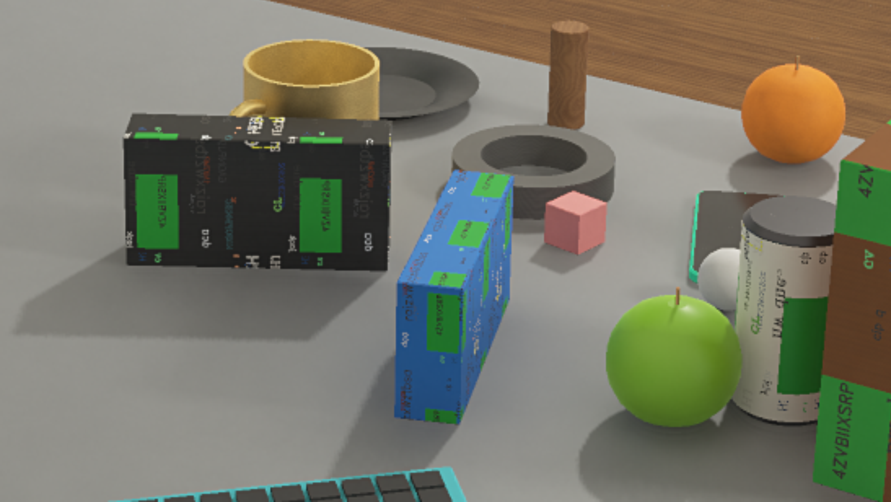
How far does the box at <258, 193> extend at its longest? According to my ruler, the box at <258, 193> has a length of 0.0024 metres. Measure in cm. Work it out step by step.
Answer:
0.0024 metres can't be right, so I'll go by the picture.
Distance ≈ 160.7 cm
Edges: (124, 189), (390, 195)
Span in the image = √((390 - 124)² + (195 - 189)²) = 266 px
Focal length ≈ 2500 px
Actual span = distance × span in the image / focal length = 160.7 × 266 / 2500 = 17.1 cm
